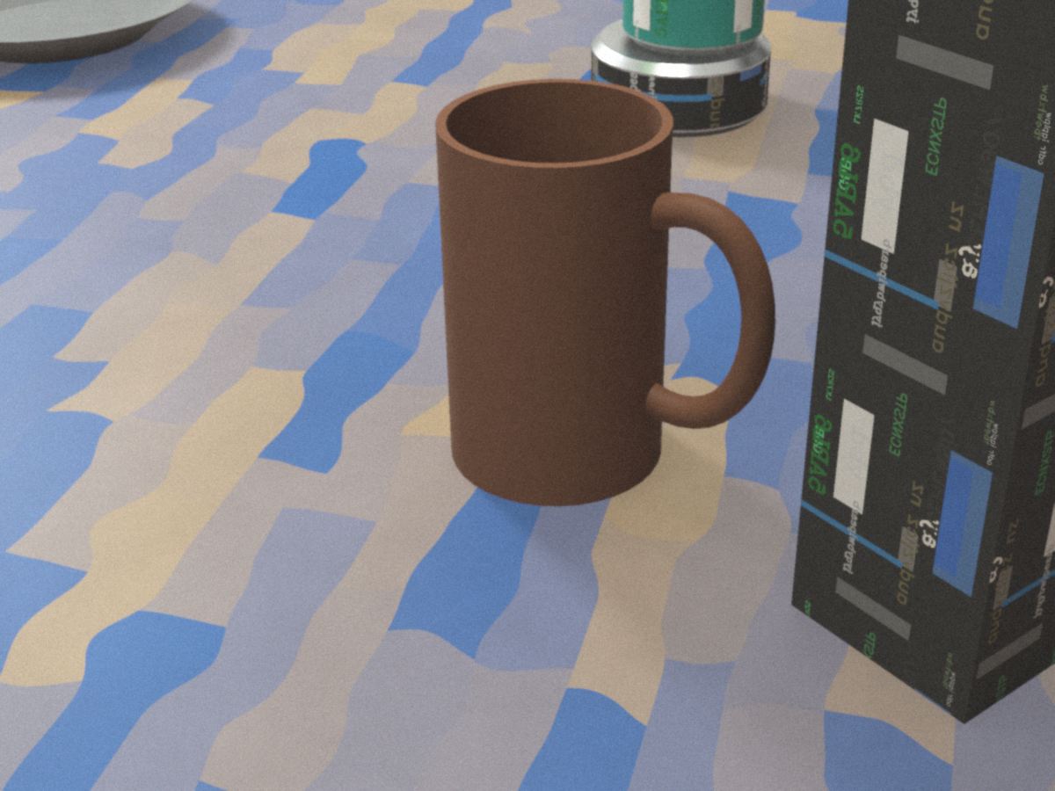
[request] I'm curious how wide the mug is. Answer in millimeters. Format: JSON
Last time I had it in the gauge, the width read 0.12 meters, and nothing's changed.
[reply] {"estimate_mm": 120}
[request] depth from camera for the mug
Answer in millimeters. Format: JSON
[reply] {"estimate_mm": 543}
